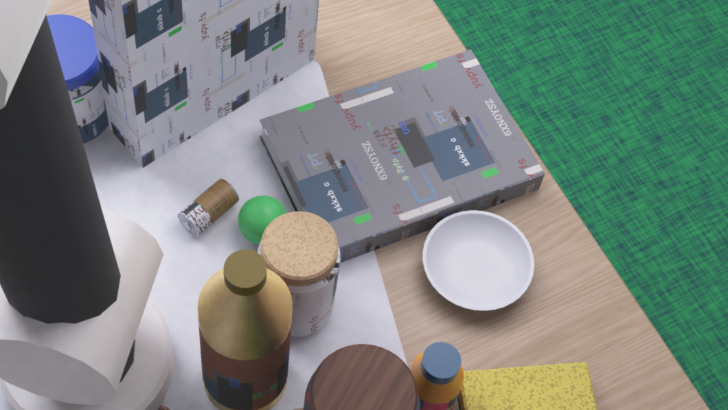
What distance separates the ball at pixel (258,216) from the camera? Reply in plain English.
I'd estimate 110.5 centimeters.
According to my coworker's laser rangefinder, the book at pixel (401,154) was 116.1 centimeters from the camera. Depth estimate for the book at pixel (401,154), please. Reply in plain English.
From what you told me, 116.1 centimeters.
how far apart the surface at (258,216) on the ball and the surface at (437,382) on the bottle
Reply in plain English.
21.9 centimeters
